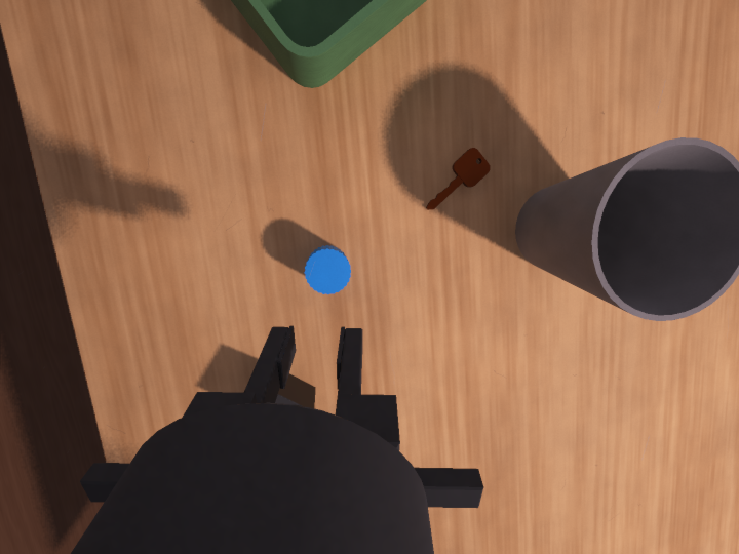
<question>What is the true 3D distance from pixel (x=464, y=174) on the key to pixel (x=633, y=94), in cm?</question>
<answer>13.7 cm</answer>
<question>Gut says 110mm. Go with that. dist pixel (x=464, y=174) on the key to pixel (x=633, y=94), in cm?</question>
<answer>13.7 cm</answer>
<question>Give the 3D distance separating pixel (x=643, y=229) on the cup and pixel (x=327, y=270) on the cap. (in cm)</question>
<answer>20.2 cm</answer>
